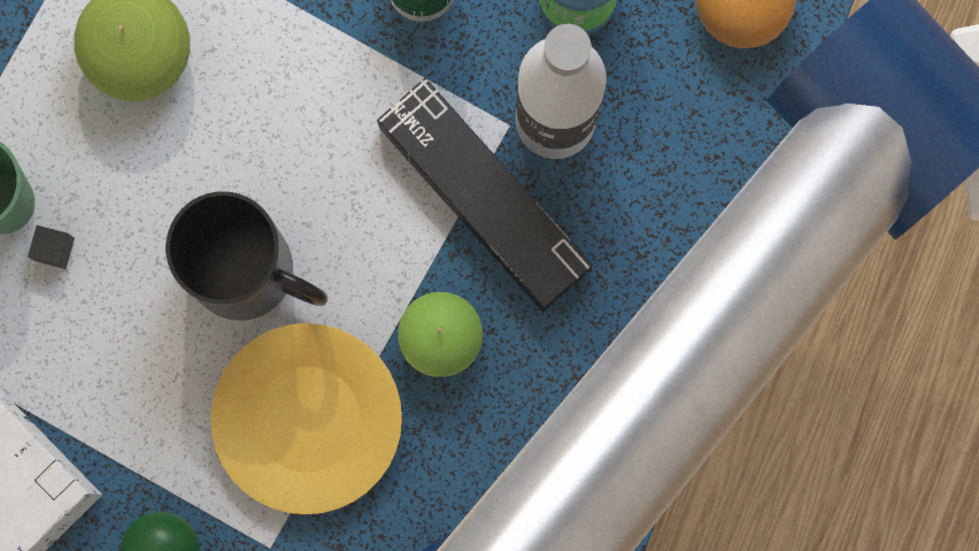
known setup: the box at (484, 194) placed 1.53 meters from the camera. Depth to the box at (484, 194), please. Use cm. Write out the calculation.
Distance: about 153.0 cm (your figure)
No estimate is needed, so the answer is 153.0 cm.
